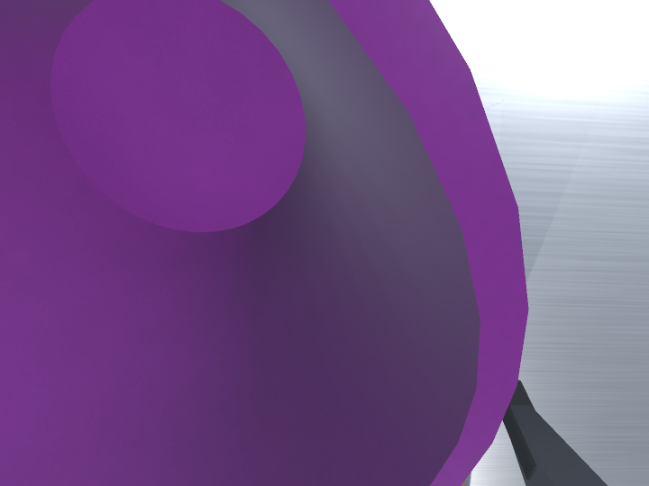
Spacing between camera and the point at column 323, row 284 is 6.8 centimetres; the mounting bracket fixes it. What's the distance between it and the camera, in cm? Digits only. 6.8
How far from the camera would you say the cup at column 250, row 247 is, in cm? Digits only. 9.6
